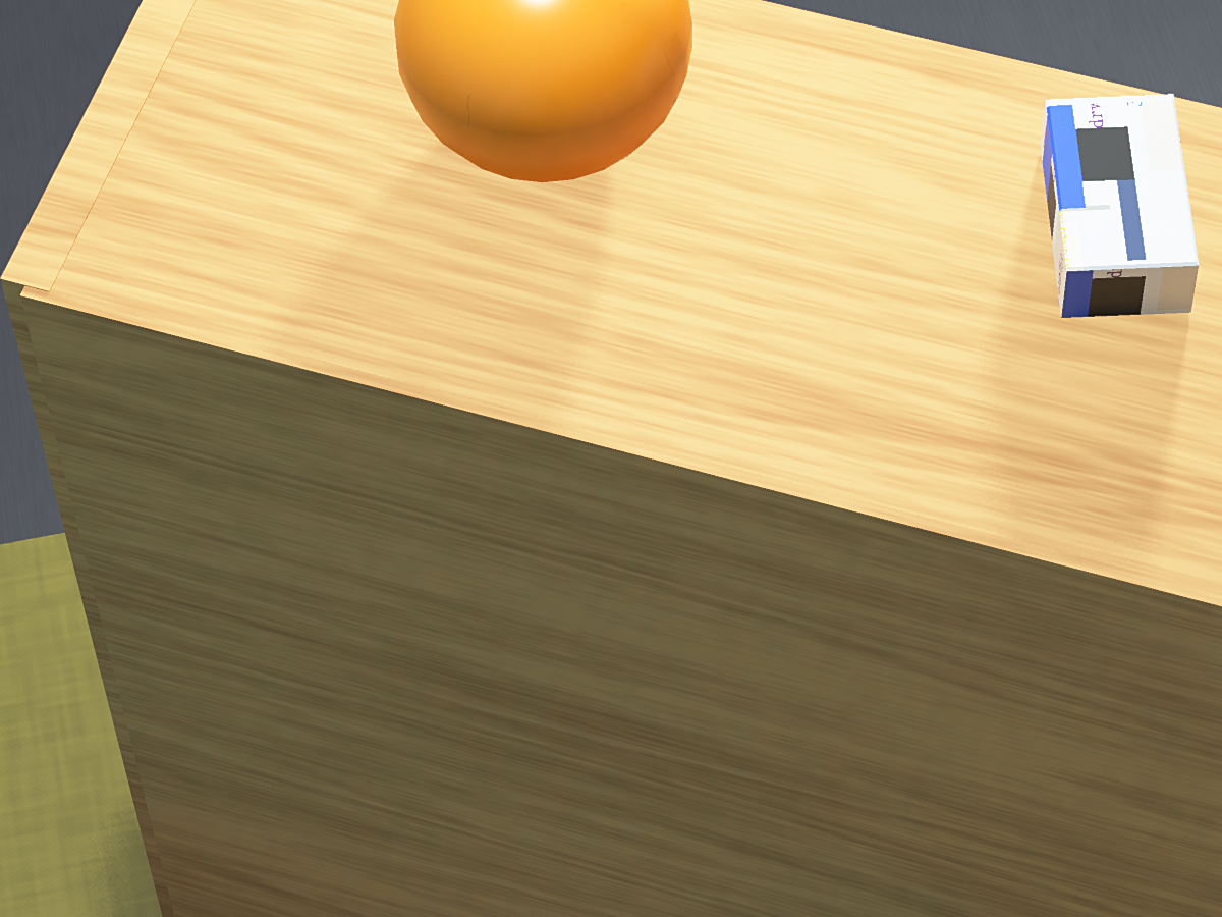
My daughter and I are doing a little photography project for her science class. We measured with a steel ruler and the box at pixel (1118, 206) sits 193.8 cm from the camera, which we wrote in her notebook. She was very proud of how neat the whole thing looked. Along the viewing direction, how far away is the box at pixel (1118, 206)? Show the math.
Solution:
Distance ≈ 193.8 cm (as stated)
Answer: 193.8 cm
